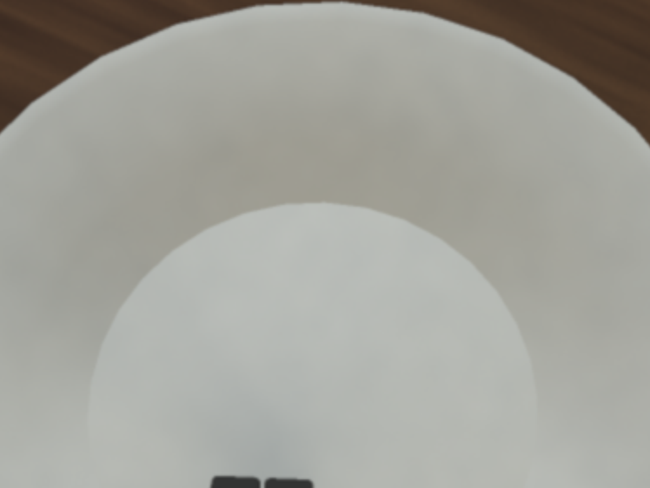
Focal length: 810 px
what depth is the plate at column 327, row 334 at 16.2cm
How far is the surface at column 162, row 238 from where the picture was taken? 15.5cm
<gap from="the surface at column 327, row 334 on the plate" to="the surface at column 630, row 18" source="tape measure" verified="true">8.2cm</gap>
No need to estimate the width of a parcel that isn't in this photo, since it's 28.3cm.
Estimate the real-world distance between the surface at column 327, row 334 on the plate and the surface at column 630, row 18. 8.2cm
